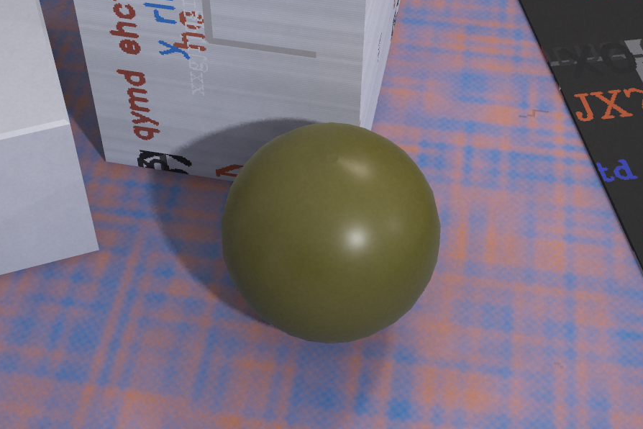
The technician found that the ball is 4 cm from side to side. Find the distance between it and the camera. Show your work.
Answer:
True span = 4.0 cm (given)
Endpoints: (234, 284), (426, 180)
Span in pixels = sqrt((426 - 234)**2 + (284 - 180)**2) = 218 px
Focal length ~ 1060 px
Distance from the camera = focal length * true span / span in pixels = 1060 * 4.0 / 218 = 19.4 cm
